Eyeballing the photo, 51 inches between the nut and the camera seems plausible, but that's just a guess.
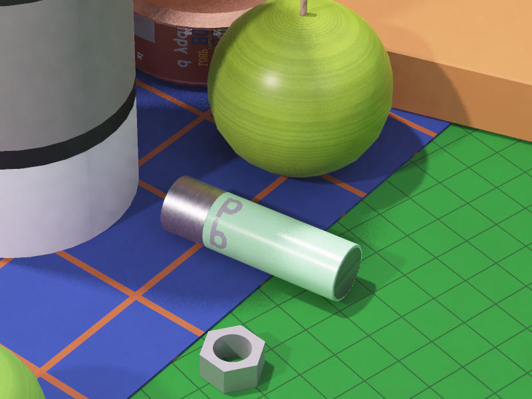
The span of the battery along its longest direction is 3 inches.
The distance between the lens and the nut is 22 inches.
